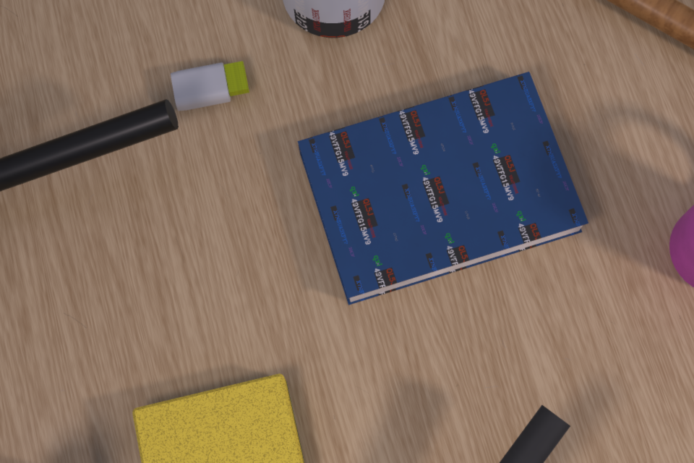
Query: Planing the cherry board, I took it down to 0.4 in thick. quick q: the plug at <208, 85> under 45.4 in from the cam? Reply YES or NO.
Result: YES
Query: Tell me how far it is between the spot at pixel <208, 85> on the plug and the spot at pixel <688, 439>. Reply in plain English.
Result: The Euclidean distance from the spot at pixel <208, 85> on the plug to the spot at pixel <688, 439> measures 16.8 in.
